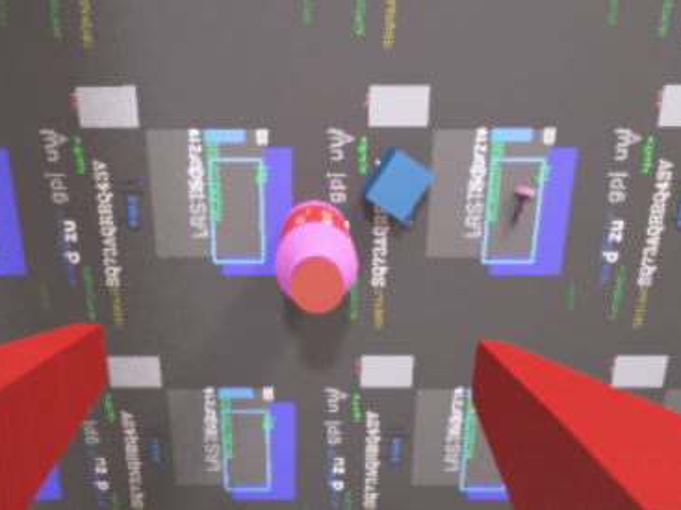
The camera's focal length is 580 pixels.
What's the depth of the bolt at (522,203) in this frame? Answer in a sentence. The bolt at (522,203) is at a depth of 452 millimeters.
It's 452 millimeters.
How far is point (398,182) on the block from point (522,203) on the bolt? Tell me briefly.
105 millimeters
